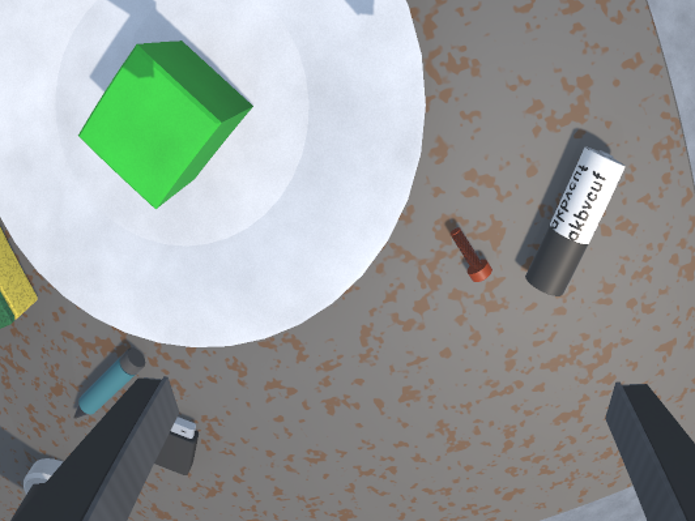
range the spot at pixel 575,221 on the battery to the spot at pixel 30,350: 34.3 centimetres
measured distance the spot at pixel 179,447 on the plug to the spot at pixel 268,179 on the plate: 18.7 centimetres
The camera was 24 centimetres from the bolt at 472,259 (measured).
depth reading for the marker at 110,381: 28.9 centimetres
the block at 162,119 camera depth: 18.2 centimetres
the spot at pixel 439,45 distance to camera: 20.8 centimetres
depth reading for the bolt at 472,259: 24 centimetres
